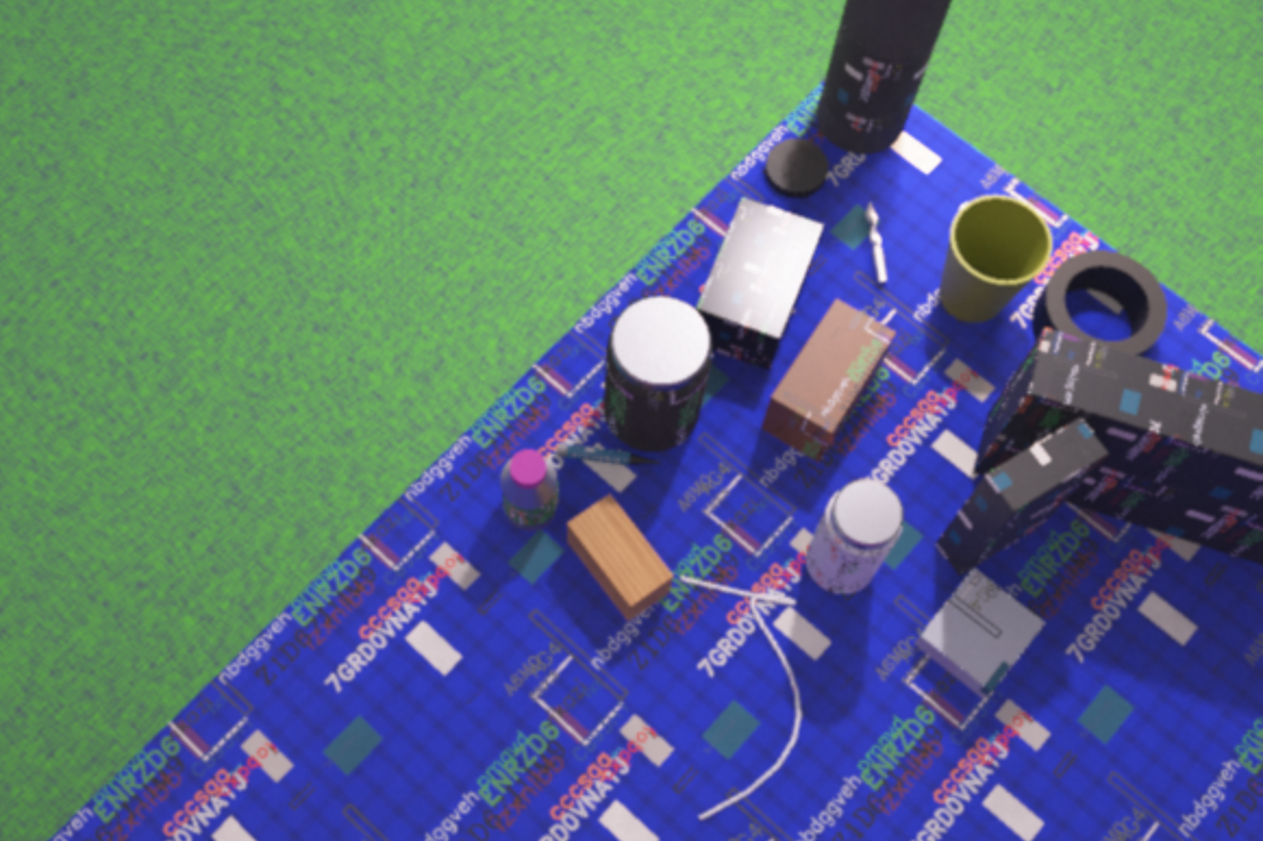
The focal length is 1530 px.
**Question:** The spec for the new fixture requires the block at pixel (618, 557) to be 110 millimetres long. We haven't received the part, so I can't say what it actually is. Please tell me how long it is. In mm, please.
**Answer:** About 95 mm.

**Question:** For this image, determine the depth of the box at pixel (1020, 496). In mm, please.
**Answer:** About 1169 mm.

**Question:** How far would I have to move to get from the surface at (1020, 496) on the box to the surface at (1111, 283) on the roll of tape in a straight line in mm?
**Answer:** About 342 mm.

